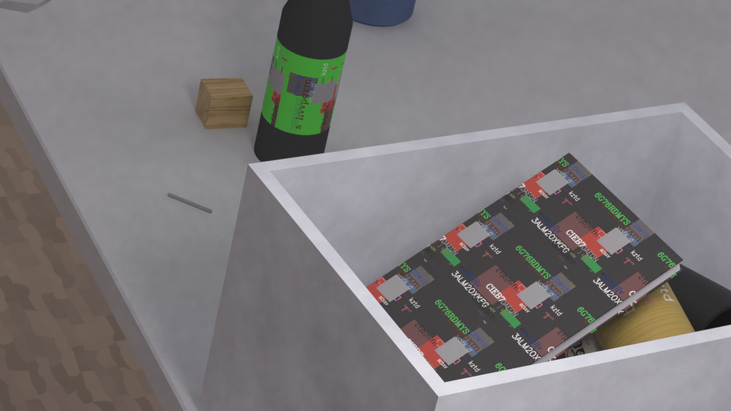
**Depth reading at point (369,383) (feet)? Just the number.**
5.2

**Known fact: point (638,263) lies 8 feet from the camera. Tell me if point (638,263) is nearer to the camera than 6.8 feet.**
No.

